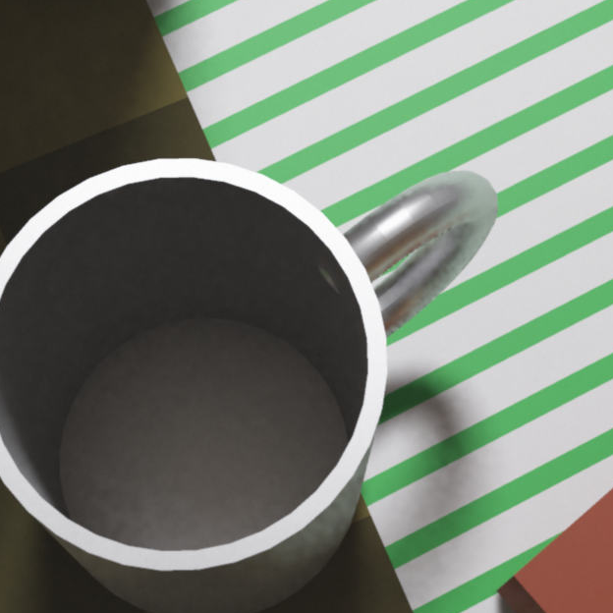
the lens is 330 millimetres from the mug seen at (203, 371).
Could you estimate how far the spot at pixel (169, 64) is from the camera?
345 millimetres
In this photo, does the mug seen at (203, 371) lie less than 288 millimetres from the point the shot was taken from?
No
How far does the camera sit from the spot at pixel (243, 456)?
327 millimetres
